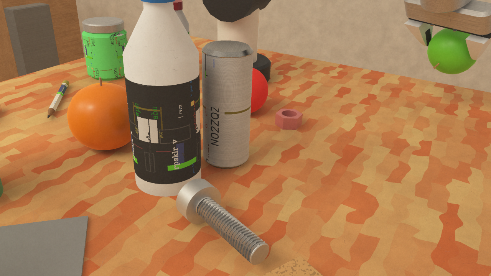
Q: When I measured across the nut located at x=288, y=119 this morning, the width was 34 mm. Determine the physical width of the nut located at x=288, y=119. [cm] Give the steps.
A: True span = 3.4 cm (given)
There's nothing to calculate: the width is 3.4 cm.
